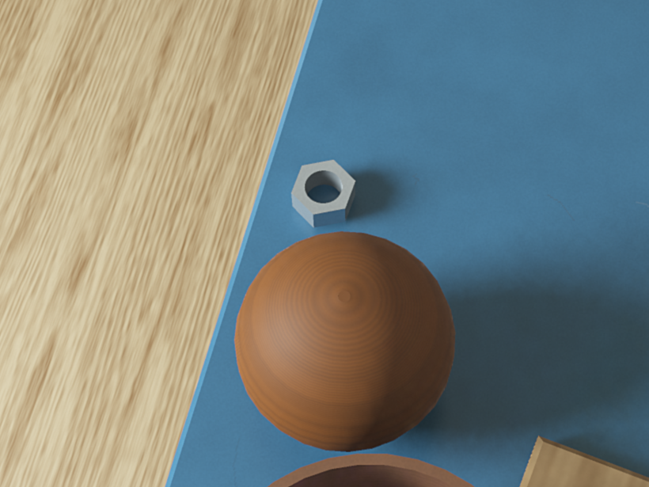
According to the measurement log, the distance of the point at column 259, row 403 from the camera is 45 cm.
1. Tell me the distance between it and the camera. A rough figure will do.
45 cm
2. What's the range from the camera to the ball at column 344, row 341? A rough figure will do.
approximately 43 cm
